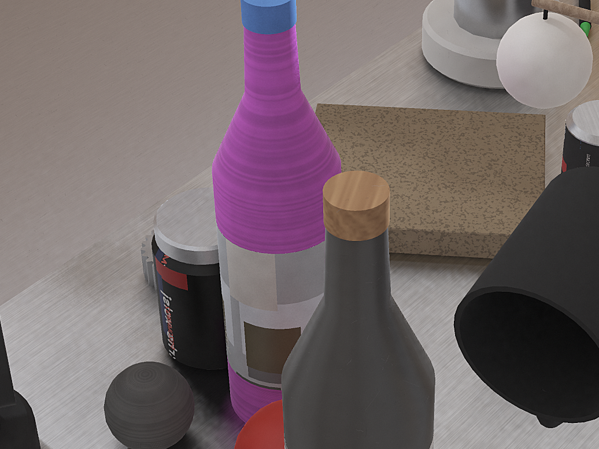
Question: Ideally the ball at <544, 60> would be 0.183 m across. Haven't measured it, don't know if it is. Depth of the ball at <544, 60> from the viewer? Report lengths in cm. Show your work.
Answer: True size ≈ 5.6 cm
Opposite edges: (502, 39), (587, 82)
Size in the image = √((587 − 502)² + (82 − 39)²) = 95 px
Focal length ≈ 1520 px
Distance from the camera = focal length × true size ÷ size in the image = 1520 × 5.6 ÷ 95 = 89.6 cm
